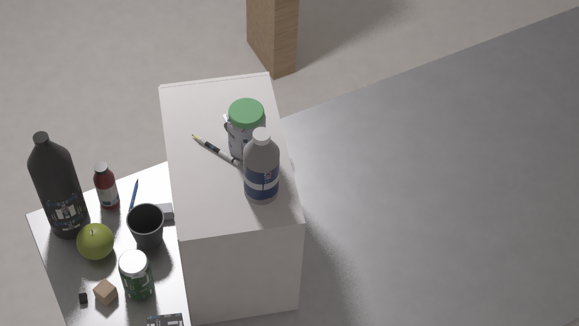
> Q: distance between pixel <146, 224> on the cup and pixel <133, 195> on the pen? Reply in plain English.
It's about 0.3ft.
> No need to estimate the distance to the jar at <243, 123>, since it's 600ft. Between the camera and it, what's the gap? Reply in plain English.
Roughly 4.5ft. The 600ft figure must have the wrong number or unit.
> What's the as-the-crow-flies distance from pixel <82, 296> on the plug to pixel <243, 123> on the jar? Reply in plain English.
Somewhere around 1.8ft.
